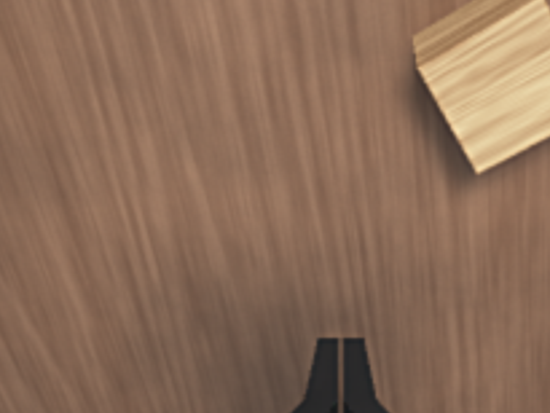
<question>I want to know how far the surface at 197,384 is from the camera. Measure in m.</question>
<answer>about 0.354 metres</answer>
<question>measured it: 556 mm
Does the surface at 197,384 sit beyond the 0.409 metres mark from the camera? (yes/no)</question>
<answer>yes</answer>
